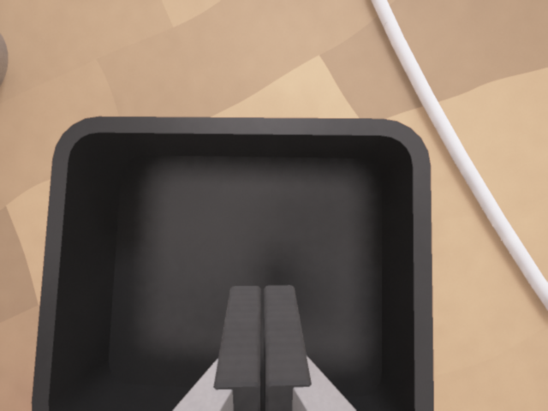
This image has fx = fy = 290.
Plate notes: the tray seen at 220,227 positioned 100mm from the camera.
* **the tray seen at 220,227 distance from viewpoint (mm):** 100
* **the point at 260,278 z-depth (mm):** 98
